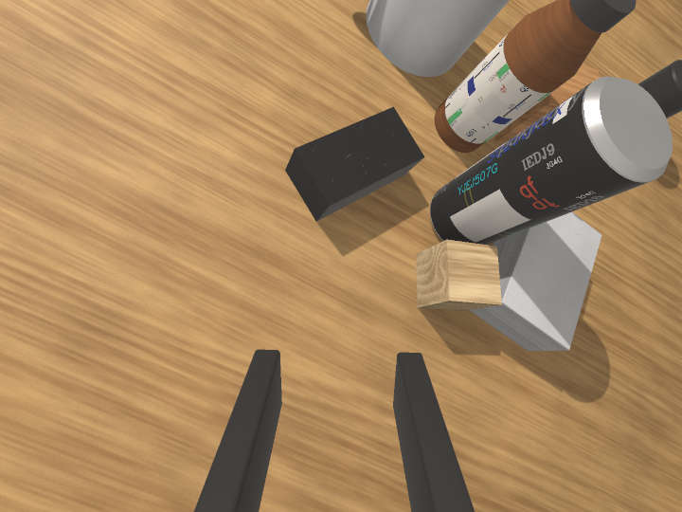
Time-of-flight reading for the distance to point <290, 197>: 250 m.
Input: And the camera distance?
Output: About 254 mm, going by the photo. Is 250 m a typo?
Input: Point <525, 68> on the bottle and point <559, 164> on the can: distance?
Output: The distance is about 83 mm.
